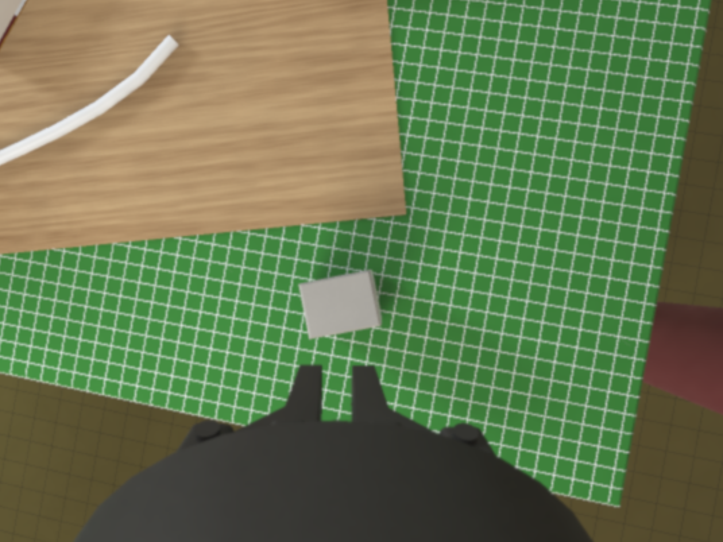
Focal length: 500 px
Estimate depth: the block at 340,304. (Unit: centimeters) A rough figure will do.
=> 22
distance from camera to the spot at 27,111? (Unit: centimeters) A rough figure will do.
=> 26
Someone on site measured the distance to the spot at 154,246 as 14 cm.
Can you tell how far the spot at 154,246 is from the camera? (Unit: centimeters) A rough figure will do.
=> 14
